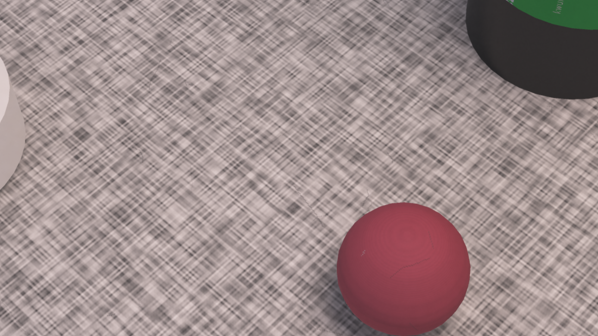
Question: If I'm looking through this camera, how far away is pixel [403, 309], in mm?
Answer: 362

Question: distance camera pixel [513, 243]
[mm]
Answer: 410

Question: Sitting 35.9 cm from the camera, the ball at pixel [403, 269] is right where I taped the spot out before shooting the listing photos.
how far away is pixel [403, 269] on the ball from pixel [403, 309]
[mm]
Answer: 13

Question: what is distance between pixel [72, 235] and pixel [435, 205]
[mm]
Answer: 128

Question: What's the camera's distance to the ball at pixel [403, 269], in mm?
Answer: 359

